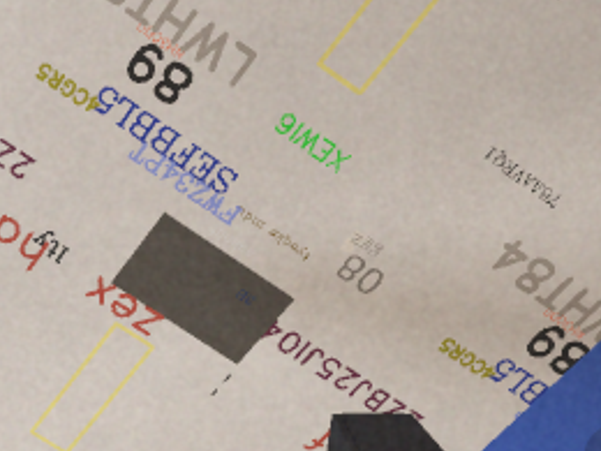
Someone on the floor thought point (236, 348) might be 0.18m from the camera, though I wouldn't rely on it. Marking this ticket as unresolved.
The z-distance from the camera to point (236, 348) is 0.19m.
